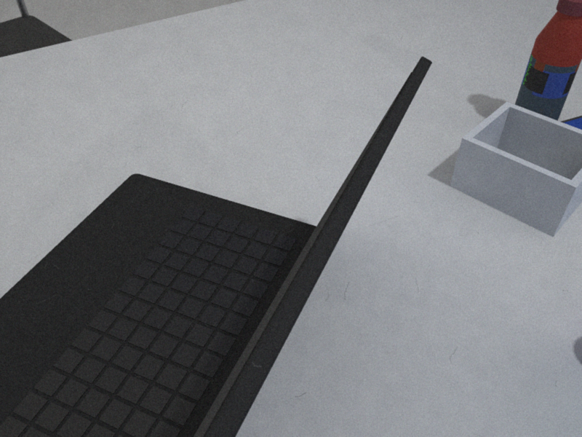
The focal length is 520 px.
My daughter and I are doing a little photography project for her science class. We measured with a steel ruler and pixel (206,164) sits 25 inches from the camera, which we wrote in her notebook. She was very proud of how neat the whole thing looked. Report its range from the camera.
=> 25 inches
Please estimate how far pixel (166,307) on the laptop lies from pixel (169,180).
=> 7.9 inches
